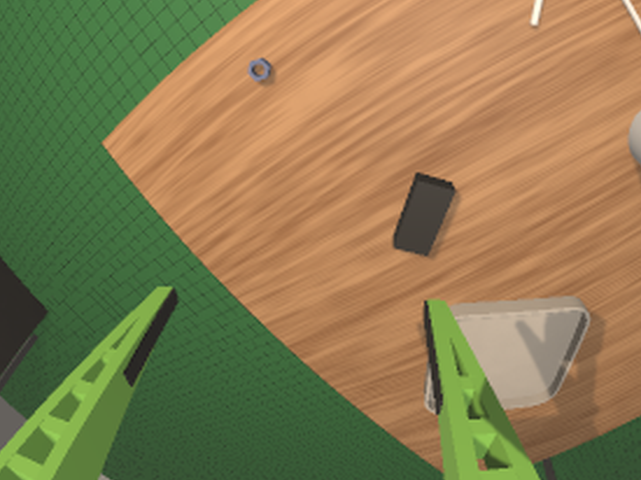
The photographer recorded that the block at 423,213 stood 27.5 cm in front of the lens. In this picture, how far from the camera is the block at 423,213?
27.5 cm

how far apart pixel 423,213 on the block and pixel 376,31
12.9 cm

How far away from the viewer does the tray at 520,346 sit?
35.6 cm

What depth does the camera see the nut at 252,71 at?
24.4 cm

